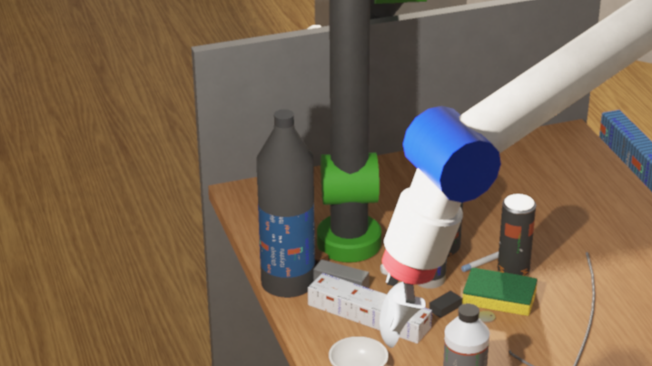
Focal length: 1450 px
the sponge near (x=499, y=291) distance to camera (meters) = 2.27
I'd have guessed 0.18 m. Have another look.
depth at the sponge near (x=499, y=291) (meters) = 2.27
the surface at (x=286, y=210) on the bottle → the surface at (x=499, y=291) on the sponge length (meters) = 0.36
